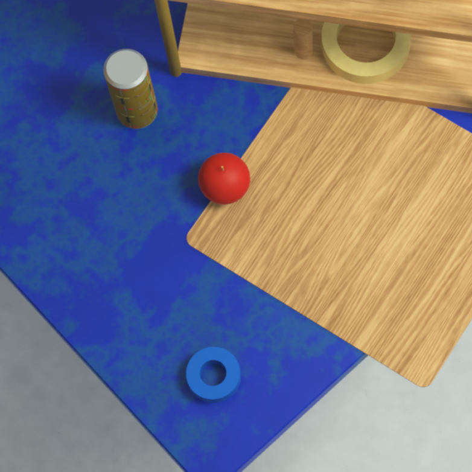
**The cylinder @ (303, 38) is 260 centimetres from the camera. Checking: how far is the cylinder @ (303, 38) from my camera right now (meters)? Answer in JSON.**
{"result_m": 2.6}

